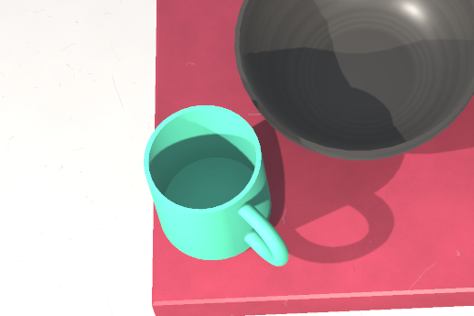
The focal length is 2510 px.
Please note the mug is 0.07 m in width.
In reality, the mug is 0.07 m wide.
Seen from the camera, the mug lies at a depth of 1.62 m.
